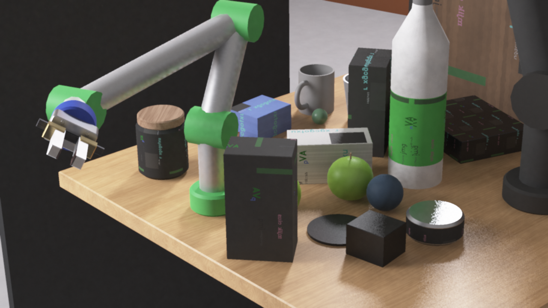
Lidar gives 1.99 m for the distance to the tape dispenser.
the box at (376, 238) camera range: 1.53 m
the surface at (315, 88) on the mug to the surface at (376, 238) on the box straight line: 0.56 m
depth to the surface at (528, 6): 1.59 m
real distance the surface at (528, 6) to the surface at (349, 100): 0.37 m
